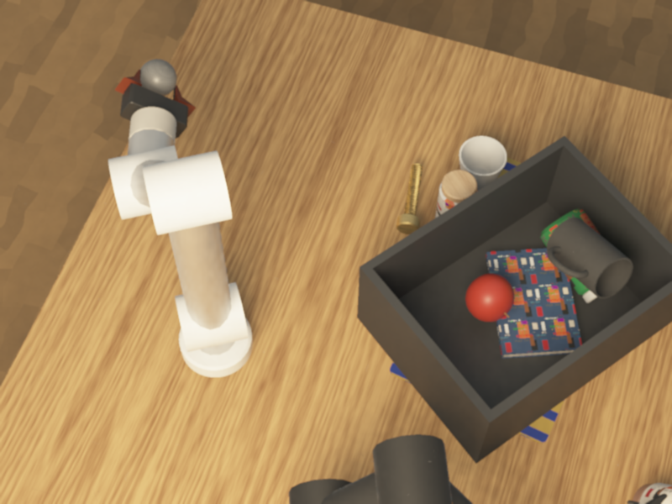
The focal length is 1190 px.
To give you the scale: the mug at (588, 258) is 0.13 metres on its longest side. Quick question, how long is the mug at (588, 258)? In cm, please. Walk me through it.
Actual size = 13.0 cm, as given
Answer: 13.0 cm
